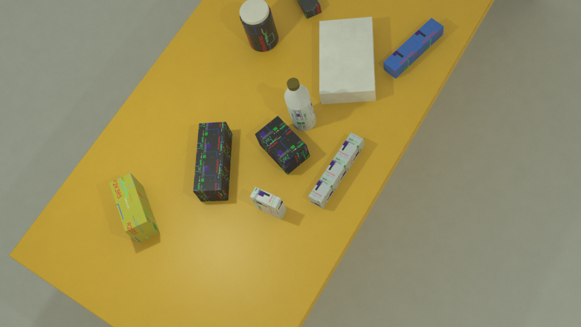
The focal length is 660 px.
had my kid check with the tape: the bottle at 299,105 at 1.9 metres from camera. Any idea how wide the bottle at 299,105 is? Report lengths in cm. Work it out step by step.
Depth = 190.0 cm (from the question)
Edges: (287, 107), (311, 100)
Size in pixels = sqrt((311 - 287)**2 + (107 - 100)**2) = 25 px
True size = depth * size in pixels / focal length = 190.0 * 25 / 660 = 7.2 cm
